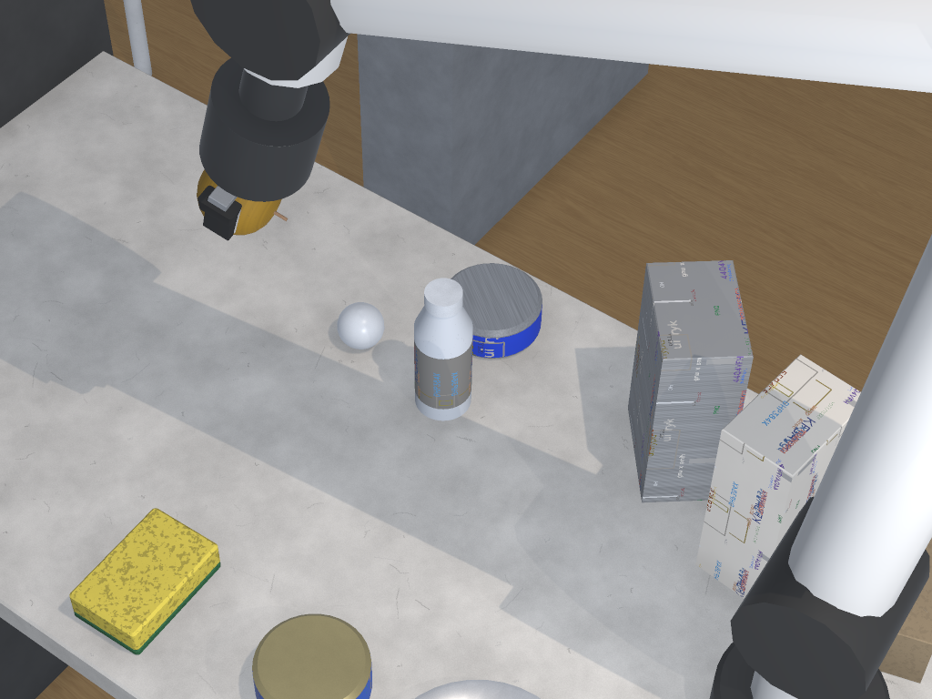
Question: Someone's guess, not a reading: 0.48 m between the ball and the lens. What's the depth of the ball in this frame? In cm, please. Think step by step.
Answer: True span ≈ 3.9 cm
Endpoints: (337, 325), (383, 325)
Span in pixels = 383 − 337 = 46 px
Focal length ≈ 1790 px
Depth = focal length × true span / span in pixels = 1790 × 3.9 / 46 = 151.8 cm
